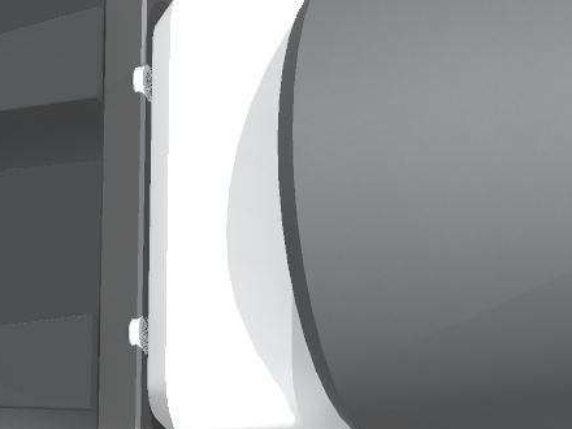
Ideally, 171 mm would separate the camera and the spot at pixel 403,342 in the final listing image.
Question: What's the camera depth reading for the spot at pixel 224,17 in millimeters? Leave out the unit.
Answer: 577

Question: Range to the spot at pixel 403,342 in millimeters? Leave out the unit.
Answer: 546

